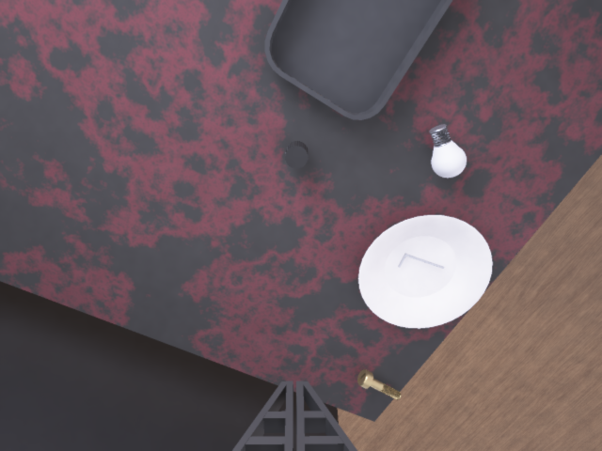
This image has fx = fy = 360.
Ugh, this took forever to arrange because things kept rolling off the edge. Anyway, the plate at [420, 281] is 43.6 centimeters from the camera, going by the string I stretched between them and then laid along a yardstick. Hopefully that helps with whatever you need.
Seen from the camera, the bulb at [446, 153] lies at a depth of 34.9 centimeters.
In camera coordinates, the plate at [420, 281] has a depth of 43.6 centimeters.
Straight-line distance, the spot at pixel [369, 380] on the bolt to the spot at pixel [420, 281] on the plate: 15.8 centimeters.
